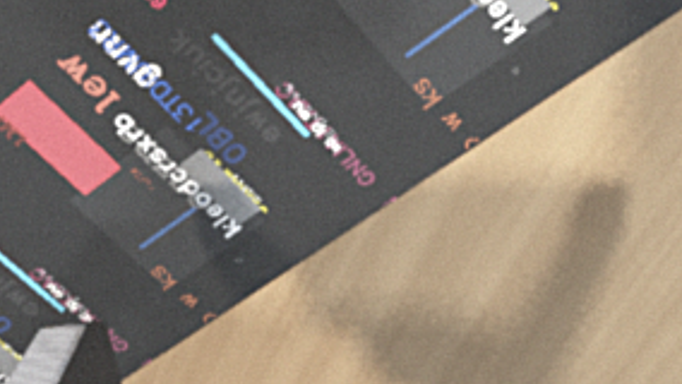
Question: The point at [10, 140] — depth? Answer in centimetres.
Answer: Approx. 15.4 centimetres

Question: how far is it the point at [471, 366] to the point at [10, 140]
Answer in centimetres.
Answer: Approx. 10.5 centimetres

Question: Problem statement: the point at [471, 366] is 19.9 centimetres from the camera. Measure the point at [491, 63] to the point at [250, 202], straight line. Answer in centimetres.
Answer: Approx. 4.7 centimetres

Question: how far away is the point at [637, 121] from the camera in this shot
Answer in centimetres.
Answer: Approx. 16.4 centimetres

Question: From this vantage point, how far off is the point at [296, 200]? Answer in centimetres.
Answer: Approx. 15.3 centimetres

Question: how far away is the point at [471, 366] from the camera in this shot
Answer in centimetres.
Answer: 19.9 centimetres

